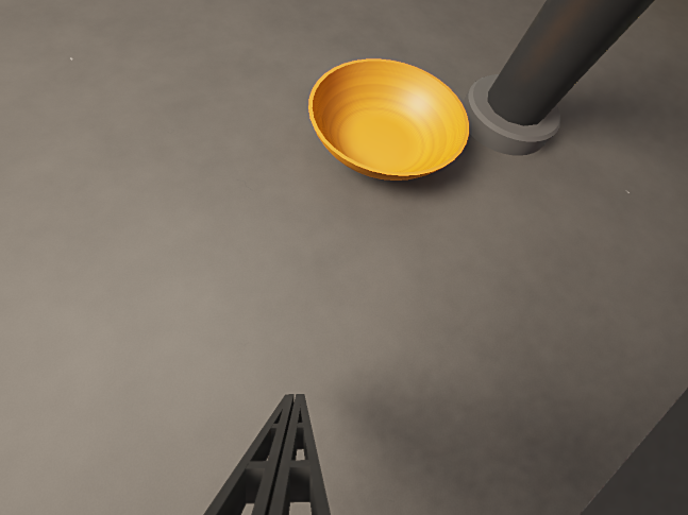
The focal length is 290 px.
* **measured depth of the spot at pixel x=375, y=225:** 23.4 centimetres
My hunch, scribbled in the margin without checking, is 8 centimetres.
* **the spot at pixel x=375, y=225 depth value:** 23.4 centimetres
